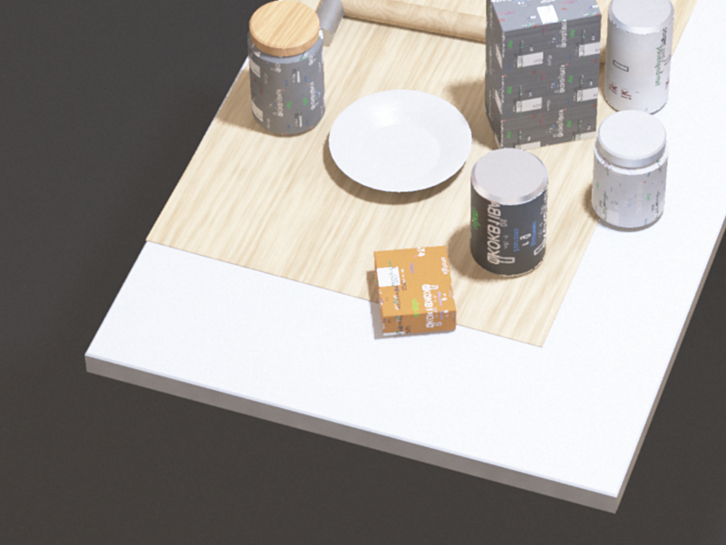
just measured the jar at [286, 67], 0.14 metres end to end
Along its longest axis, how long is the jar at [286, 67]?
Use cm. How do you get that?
True size ≈ 14.0 cm (from the question)
There's nothing to calculate: the length is 14.0 cm.
